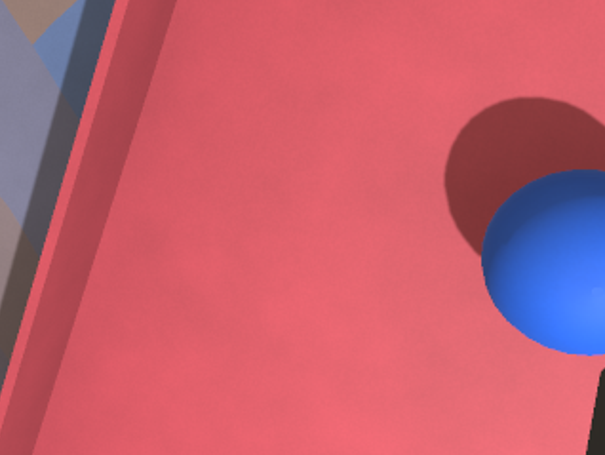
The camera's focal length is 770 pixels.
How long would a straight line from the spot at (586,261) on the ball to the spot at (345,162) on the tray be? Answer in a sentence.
Measured point to point, the spot at (586,261) on the ball and the spot at (345,162) on the tray are 7 cm apart.
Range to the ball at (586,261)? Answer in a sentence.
Measured from the camera, the ball at (586,261) is 17.1 cm away.
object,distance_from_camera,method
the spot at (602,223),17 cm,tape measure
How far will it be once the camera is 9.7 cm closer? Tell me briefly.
That comes to 7.3 cm.
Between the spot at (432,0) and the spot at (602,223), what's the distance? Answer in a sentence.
As the crow flies, the spot at (432,0) to the spot at (602,223) is 6.9 cm.
